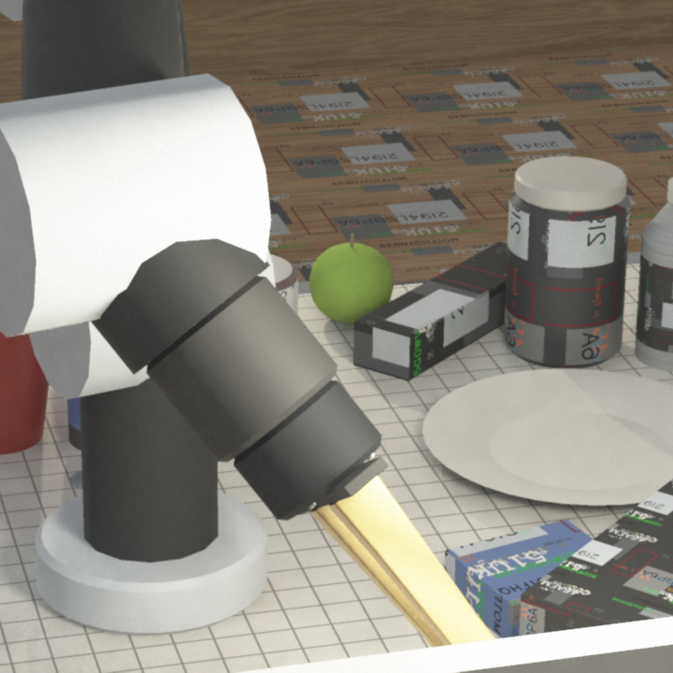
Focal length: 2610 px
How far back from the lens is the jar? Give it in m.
Approx. 1.86 m.
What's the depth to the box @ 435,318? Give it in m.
Approx. 1.89 m.
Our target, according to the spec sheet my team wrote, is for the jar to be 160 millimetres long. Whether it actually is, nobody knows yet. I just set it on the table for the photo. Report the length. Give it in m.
Approx. 0.15 m.
